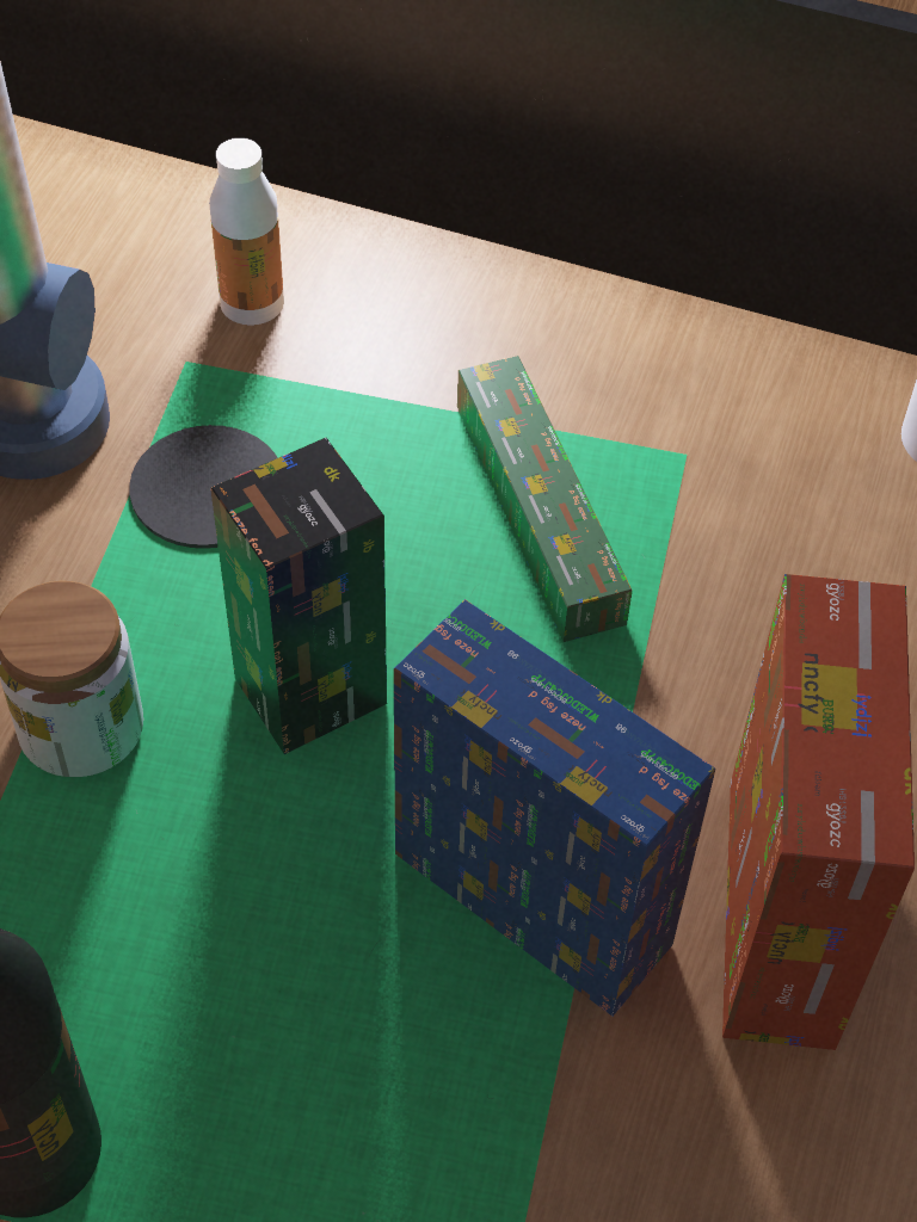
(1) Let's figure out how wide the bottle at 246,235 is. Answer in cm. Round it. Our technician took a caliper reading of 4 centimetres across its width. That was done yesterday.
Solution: 4 centimetres
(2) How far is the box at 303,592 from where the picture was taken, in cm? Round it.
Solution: The depth is 97 centimetres.
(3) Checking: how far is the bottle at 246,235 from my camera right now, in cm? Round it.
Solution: The depth is 120 centimetres.
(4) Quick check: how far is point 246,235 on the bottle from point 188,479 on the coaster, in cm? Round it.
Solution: Straight line: 15 centimetres.
